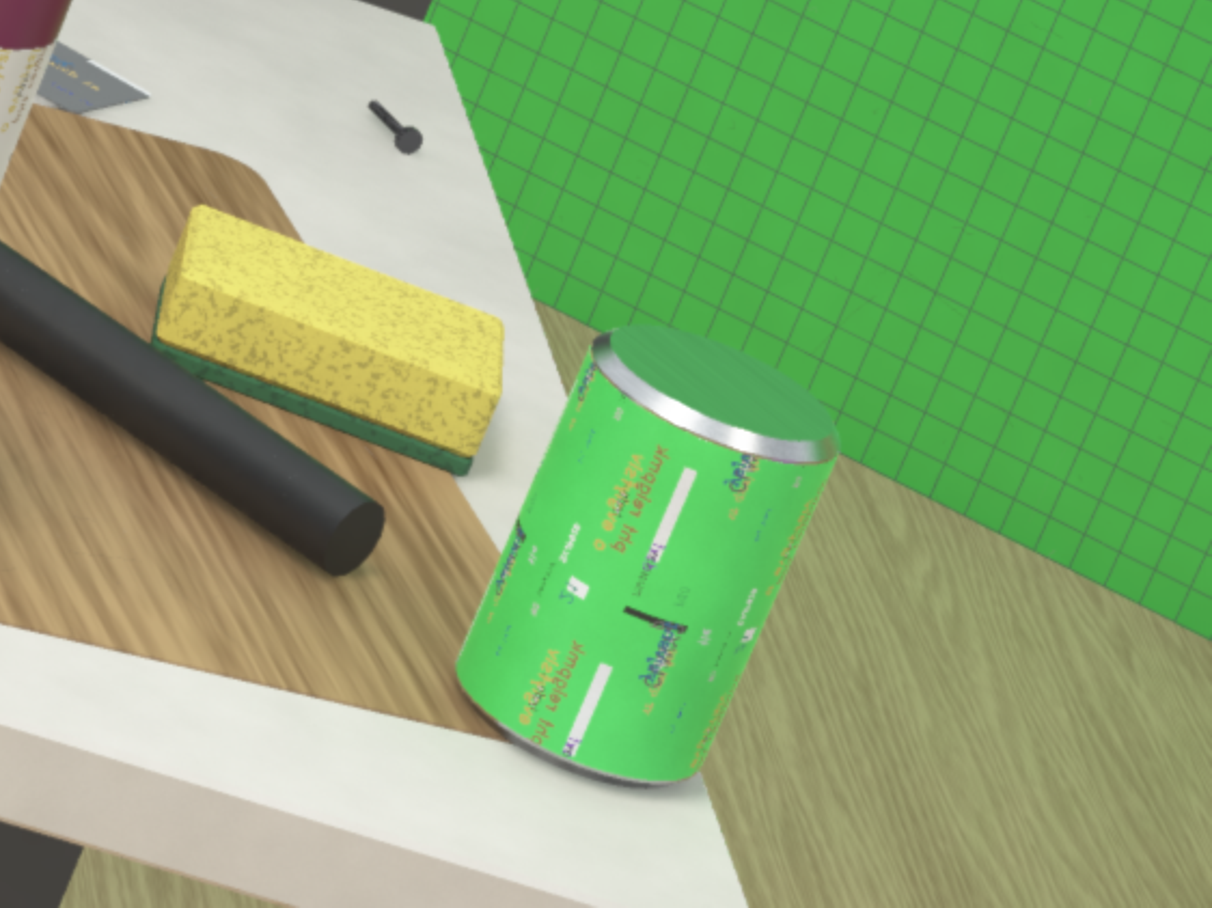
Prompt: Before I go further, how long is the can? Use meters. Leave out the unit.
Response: 0.13

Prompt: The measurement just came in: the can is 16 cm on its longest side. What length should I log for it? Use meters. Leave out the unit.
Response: 0.16

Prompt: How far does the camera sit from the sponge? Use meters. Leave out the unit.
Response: 2.77

